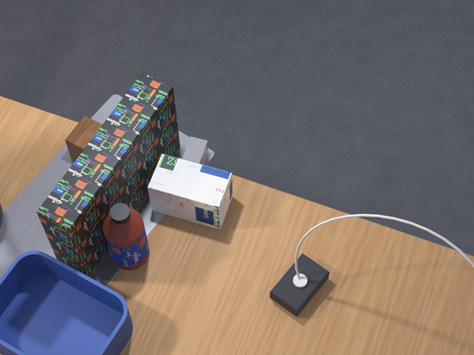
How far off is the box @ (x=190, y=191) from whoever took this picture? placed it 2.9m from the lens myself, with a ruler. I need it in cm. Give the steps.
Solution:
Depth = 290.0 cm (your figure)
Answer: 290.0 cm
